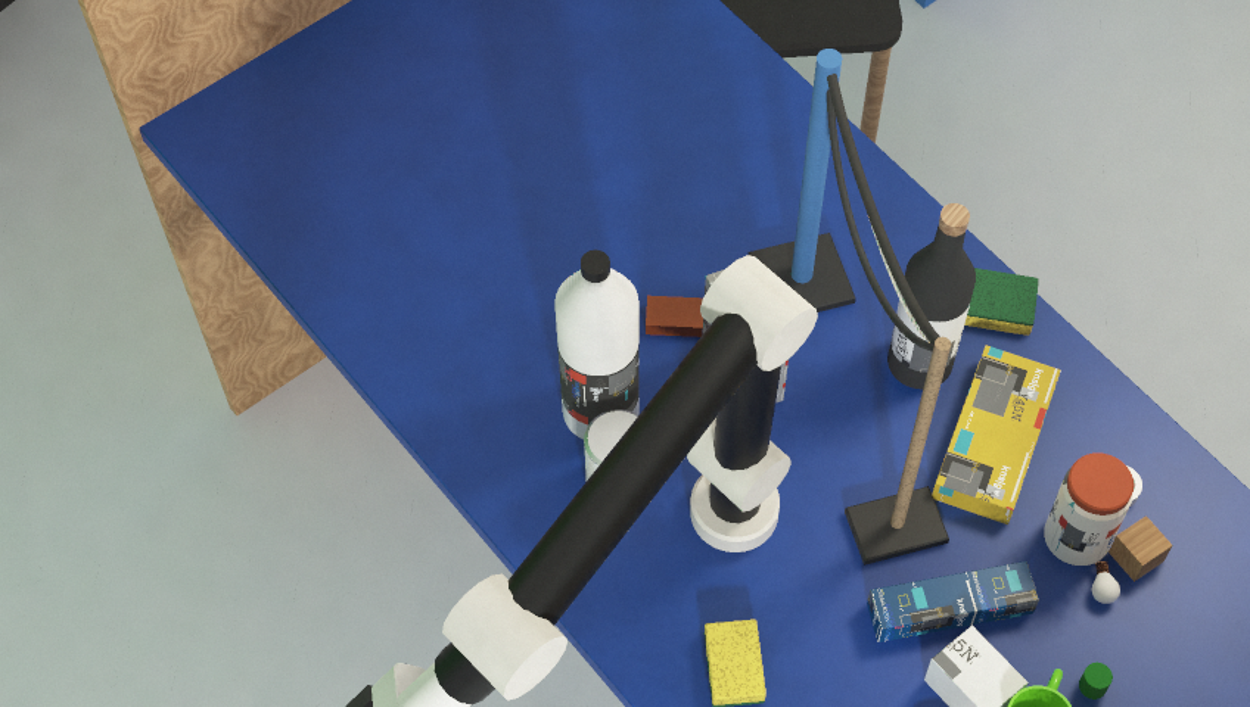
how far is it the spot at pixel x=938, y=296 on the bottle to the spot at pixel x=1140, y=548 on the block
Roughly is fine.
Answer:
Roughly 1 ft.
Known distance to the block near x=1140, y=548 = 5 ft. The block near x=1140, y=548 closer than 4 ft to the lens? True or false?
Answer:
False.
